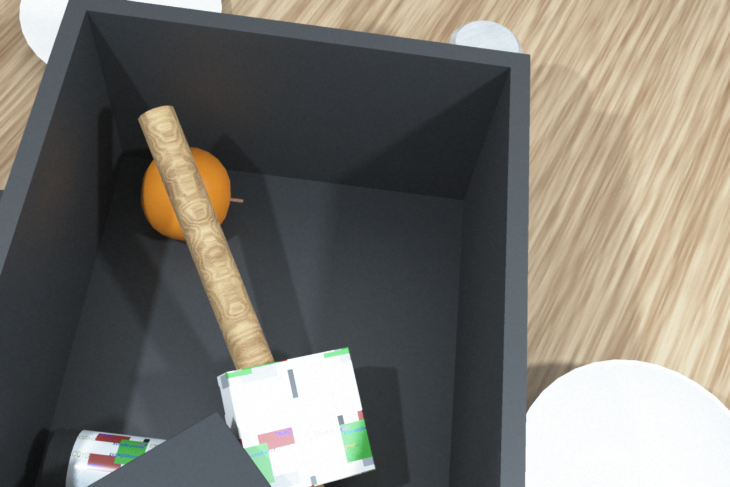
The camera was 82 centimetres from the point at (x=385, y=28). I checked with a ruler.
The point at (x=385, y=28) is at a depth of 82 centimetres.
